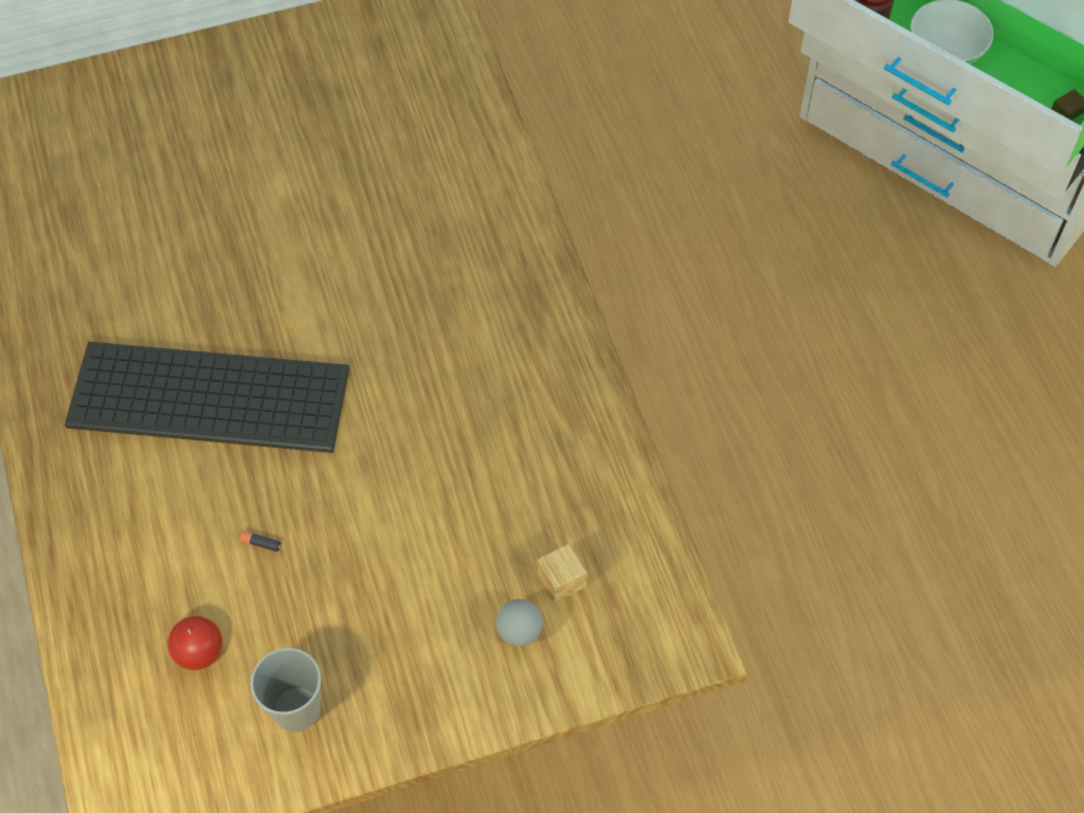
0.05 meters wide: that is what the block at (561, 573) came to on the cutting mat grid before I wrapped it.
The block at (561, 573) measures 0.05 meters across.
